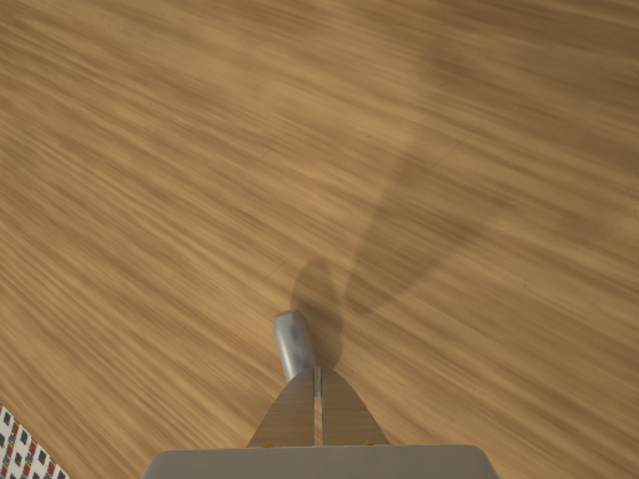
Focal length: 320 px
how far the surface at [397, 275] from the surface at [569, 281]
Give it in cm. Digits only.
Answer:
7.8
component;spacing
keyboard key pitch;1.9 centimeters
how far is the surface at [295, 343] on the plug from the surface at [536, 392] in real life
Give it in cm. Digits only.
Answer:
12.2
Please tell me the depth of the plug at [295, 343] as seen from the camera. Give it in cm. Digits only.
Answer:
17.9
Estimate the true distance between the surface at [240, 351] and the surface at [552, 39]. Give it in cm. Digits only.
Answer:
23.9
